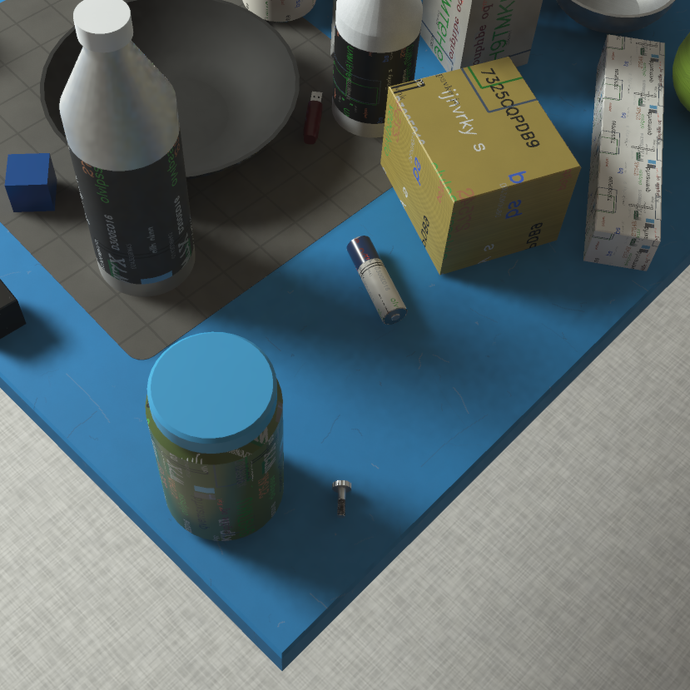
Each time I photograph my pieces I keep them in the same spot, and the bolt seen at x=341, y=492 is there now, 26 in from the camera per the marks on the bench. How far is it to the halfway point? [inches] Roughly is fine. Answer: 13
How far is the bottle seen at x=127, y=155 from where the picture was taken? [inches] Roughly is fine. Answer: 24
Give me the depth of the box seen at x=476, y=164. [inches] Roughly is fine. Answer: 28
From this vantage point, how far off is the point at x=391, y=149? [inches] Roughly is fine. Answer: 31
